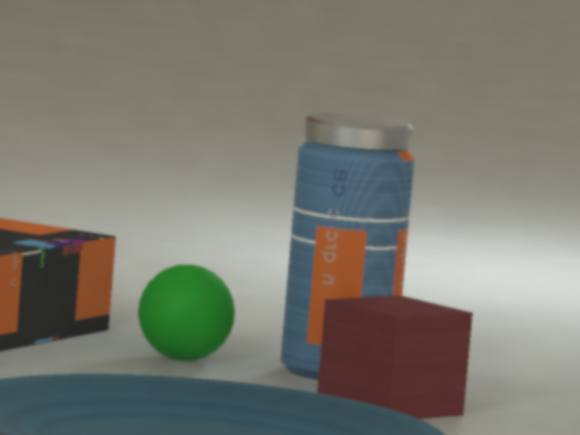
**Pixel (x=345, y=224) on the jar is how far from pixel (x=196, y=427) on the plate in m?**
Roughly 0.24 m

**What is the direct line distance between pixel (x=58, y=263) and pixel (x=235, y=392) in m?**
Roughly 0.24 m

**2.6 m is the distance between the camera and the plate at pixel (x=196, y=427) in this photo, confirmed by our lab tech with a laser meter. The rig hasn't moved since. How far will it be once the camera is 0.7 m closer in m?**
1.9 m

